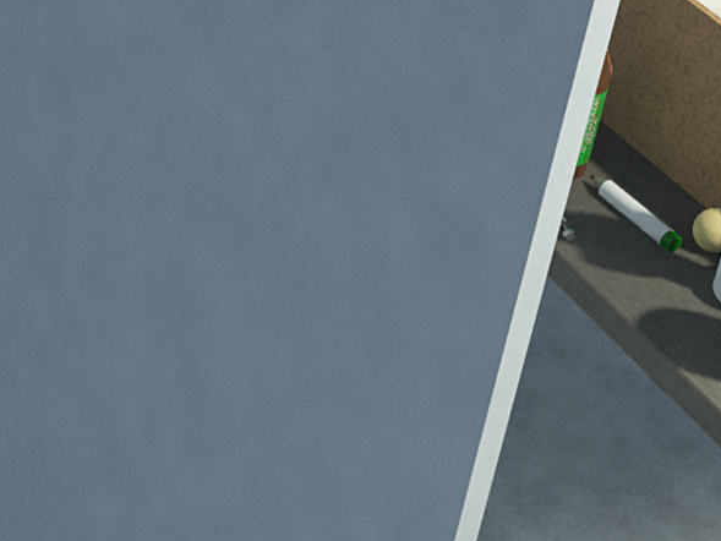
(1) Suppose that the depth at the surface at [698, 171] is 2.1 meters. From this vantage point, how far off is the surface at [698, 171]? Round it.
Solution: 2.1 meters
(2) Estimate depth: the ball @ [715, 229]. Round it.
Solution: Roughly 2 meters
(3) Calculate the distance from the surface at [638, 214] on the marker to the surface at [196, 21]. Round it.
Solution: Roughly 0.5 meters
